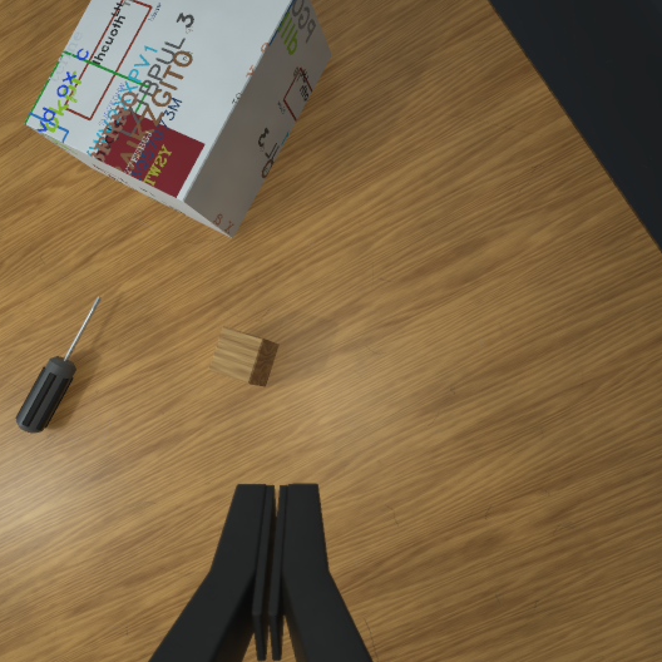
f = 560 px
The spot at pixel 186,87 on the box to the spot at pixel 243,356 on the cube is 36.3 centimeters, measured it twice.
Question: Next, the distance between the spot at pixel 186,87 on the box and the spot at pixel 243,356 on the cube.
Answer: 36.3 centimeters

